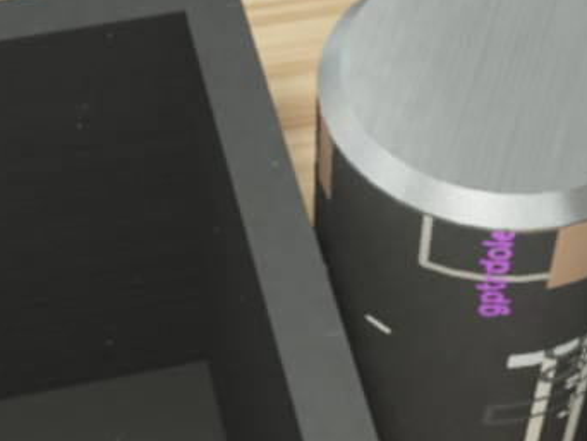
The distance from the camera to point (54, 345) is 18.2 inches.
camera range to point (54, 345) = 18.2 inches
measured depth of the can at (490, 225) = 13.3 inches
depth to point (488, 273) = 13.8 inches
